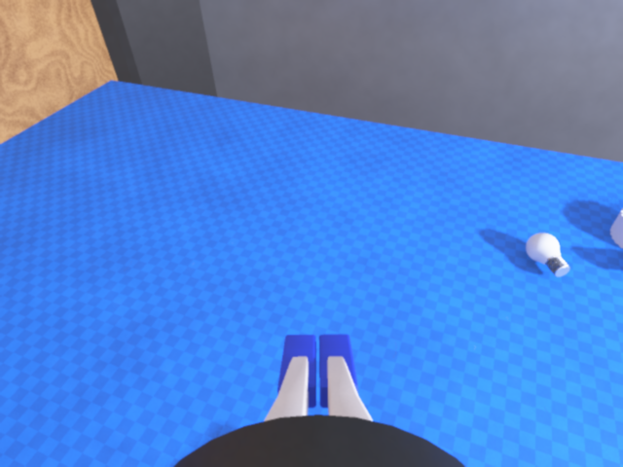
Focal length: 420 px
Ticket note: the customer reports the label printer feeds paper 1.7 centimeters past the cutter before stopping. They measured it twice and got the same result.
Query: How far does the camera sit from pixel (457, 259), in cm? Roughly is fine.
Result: 34 centimeters
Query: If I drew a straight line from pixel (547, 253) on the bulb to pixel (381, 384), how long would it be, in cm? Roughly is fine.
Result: 17 centimeters
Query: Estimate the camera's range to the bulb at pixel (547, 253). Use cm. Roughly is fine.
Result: 32 centimeters
